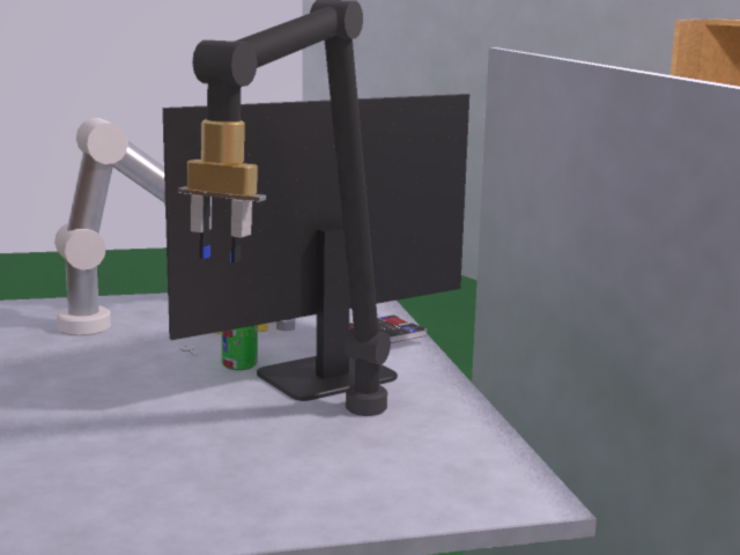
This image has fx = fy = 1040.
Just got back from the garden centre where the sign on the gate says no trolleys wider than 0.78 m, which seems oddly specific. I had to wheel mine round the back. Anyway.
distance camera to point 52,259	6.33 m
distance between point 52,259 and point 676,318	5.25 m
